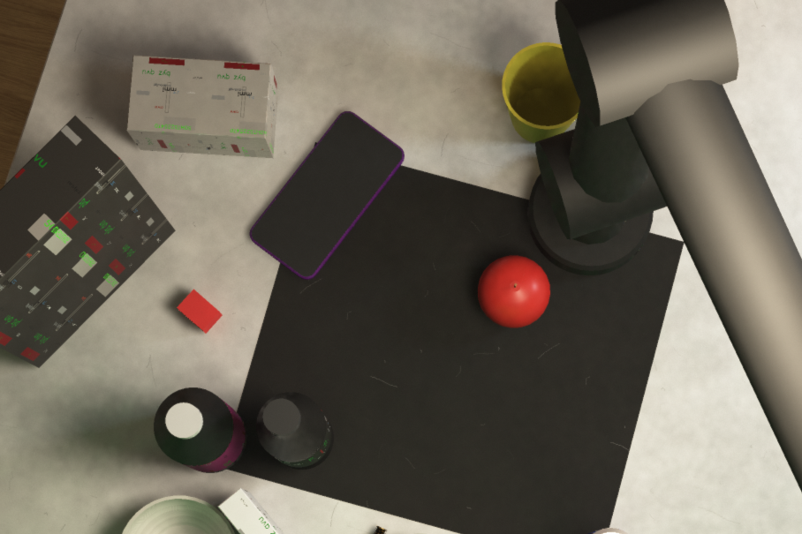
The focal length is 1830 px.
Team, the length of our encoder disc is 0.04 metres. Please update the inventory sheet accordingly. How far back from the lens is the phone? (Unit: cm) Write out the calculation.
Real size ≈ 15.9 cm
Edge pixels: (277, 259), (377, 129)
Size in the image = √((377 - 277)² + (259 - 129)²) = 164 px
Distance = focal length · real size / size in the image = 1830 · 15.9 / 164 = 177.4 cm
